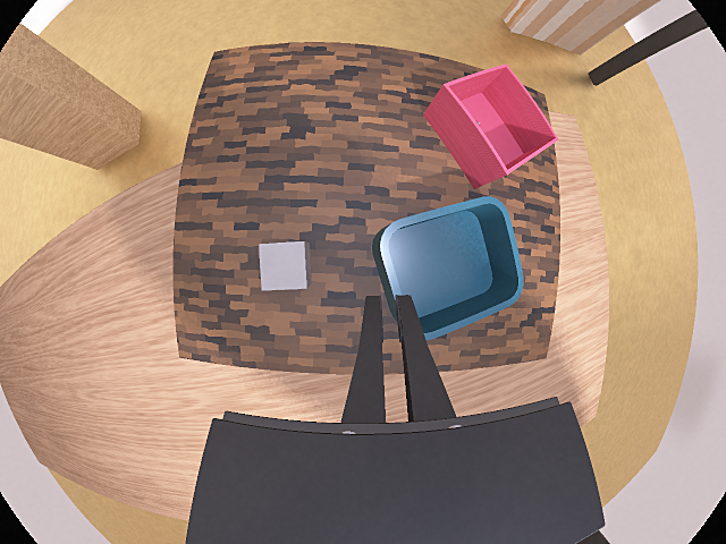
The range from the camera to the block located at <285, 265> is 22.4 cm.
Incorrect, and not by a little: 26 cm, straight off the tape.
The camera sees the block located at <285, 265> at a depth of 26 cm.
